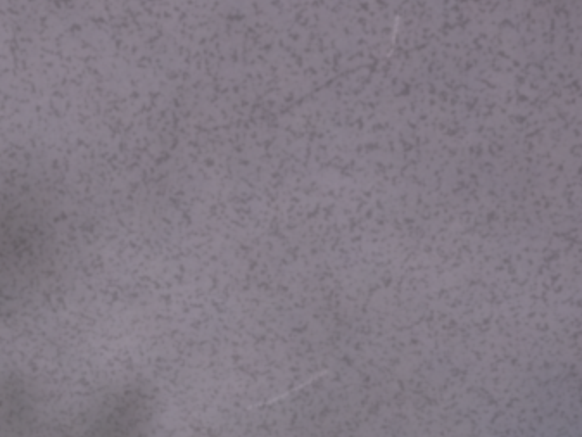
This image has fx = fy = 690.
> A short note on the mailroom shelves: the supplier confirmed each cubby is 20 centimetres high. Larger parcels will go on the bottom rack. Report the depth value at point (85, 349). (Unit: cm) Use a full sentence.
Measured from the camera, point (85, 349) is 19.4 centimetres away.
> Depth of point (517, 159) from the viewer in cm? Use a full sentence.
The scene depth at point (517, 159) is 17.4 centimetres.
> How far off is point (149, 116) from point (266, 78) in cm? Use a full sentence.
As the crow flies, point (266, 78) to point (149, 116) is 3.1 centimetres.
